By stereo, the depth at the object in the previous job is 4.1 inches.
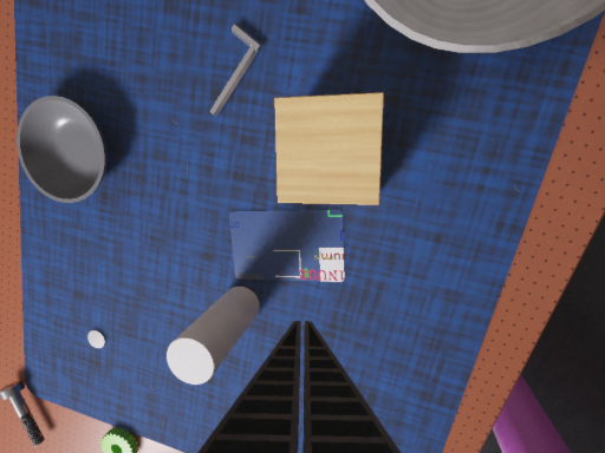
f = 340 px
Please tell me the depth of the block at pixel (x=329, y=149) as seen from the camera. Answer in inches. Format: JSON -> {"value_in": 6.9}
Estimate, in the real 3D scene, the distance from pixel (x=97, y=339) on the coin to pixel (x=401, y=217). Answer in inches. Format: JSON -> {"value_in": 11.4}
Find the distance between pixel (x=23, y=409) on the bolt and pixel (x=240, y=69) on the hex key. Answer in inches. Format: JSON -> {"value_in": 15.4}
